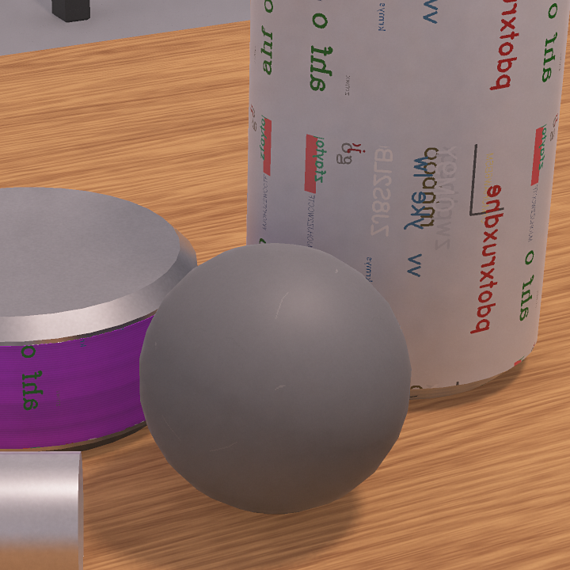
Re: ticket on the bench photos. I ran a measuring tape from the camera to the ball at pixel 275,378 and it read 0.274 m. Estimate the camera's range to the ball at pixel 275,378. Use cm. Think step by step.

Distance = 27.4 cm (from the question)
No estimate is needed, so the answer is 27.4 cm.
